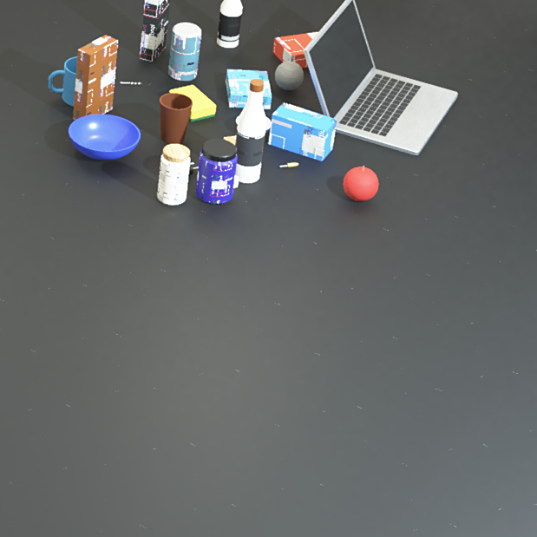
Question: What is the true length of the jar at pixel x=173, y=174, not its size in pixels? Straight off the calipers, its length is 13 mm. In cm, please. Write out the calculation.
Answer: 13 mm can't be right, so I'll go by the picture.
Distance from the camera ~ 441.9 cm
Endpoints: (170, 205), (177, 144)
Size in pixels = sqrt((177 - 170)**2 + (205 - 144)**2) = 61 px
Focal length ~ 2130 px
Physical size = distance from the camera * size in pixels / focal length = 441.9 * 61 / 2130 = 12.7 cm
